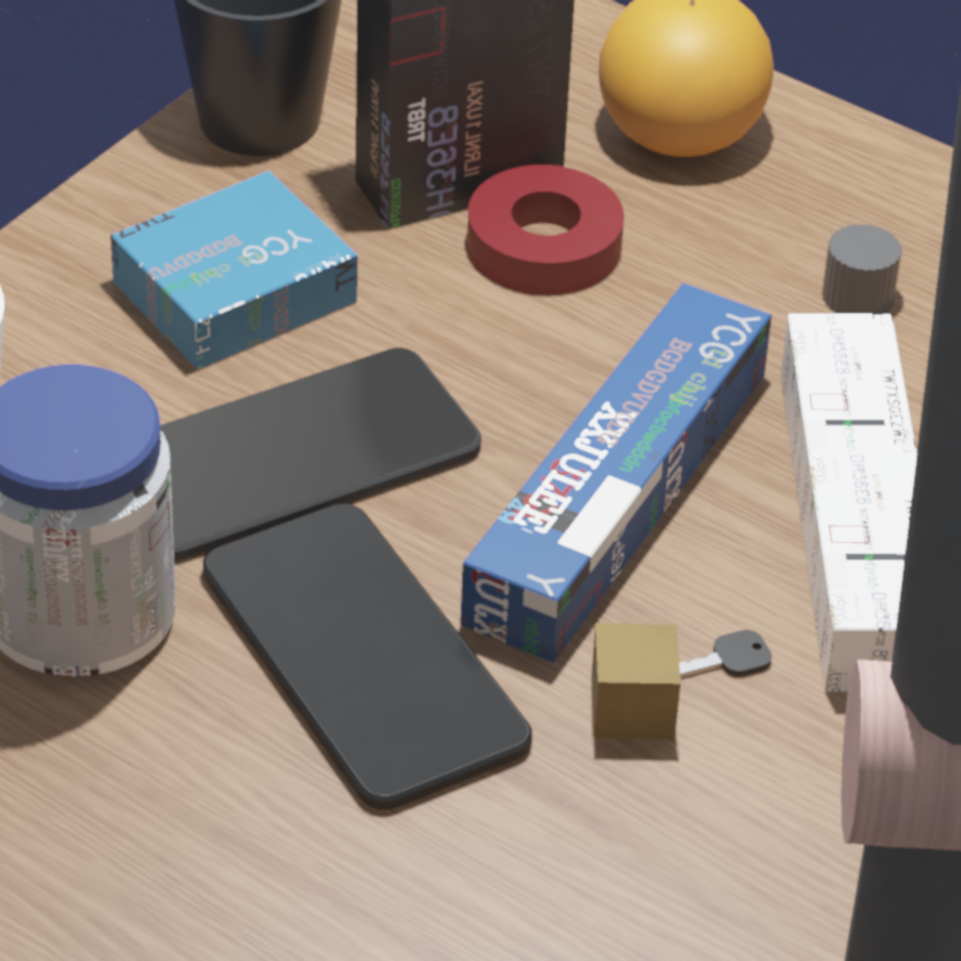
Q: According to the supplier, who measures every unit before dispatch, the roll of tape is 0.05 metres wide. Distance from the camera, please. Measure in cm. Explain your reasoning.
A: Real size = 5.0 cm (as stated)
Opposite edges: (467, 230), (622, 230)
Apparent size = 622 - 467 = 155 px
Focal length: about 3380 px
Depth = focal length * real size / apparent size = 3380 * 5.0 / 155 = 109.0 cm
